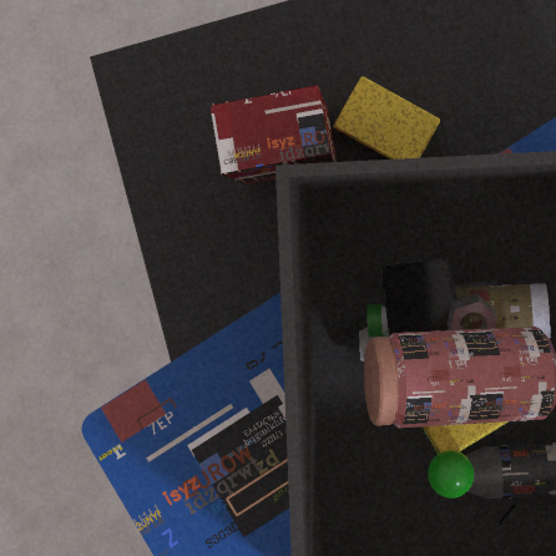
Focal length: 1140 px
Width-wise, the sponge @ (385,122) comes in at 2.3 inches.
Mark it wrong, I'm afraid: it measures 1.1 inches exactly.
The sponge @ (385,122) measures 1.1 inches across.
